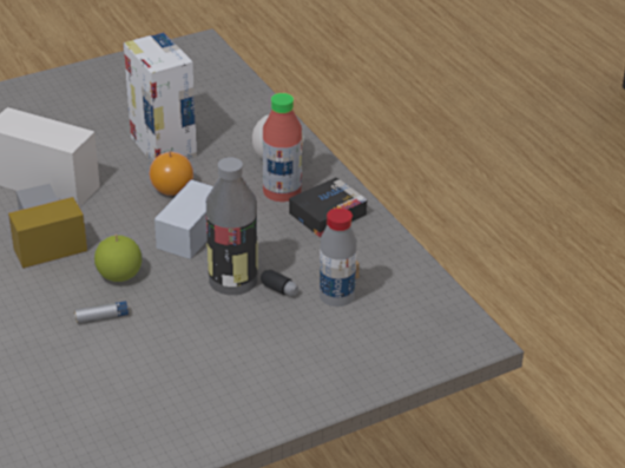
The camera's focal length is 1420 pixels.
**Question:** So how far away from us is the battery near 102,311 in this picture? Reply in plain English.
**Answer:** That's 1.76 meters.

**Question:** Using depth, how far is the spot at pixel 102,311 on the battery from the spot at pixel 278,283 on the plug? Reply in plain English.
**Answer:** Roughly 0.23 meters in a straight line.

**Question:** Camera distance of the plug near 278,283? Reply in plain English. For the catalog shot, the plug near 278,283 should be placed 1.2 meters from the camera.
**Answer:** Estimated at 1.8 meters.

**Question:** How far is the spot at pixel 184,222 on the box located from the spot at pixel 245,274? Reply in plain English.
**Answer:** About 0.12 meters, straight-line.

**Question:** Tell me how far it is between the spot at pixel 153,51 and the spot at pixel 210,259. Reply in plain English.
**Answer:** Around 0.35 meters.

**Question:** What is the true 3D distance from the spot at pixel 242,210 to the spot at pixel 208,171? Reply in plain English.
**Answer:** approx 0.3 meters

